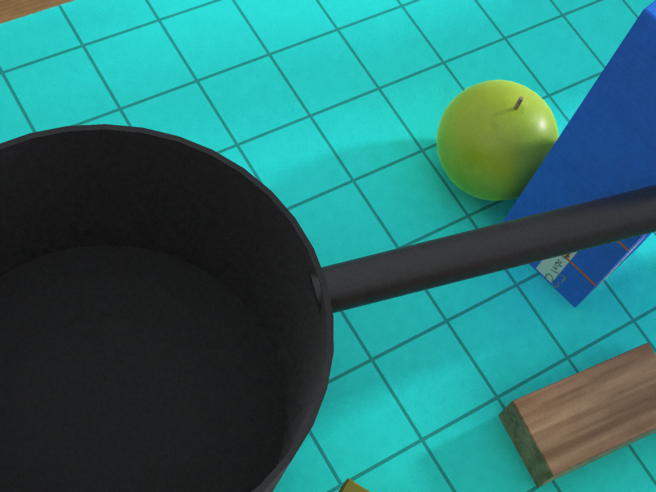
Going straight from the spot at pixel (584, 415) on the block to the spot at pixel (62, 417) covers 27.7 cm.
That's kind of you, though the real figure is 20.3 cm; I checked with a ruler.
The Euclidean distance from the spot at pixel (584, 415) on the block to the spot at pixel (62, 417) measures 20.3 cm.
